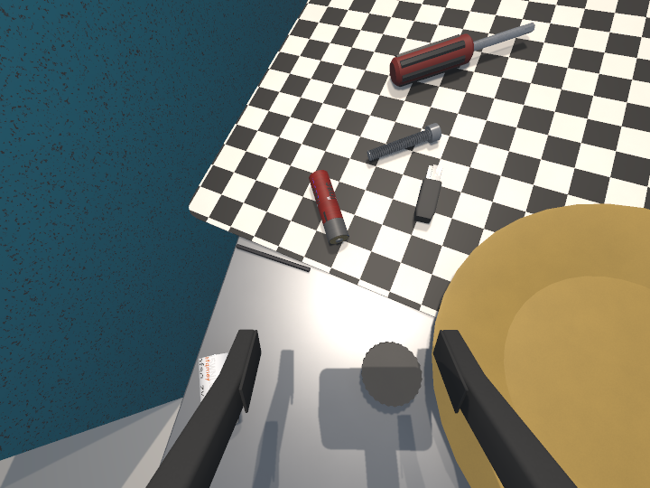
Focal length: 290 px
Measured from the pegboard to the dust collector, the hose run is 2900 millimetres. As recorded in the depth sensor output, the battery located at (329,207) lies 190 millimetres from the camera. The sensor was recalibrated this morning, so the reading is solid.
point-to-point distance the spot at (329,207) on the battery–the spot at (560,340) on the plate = 152 millimetres
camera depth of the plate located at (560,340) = 159 millimetres
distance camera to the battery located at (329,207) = 190 millimetres
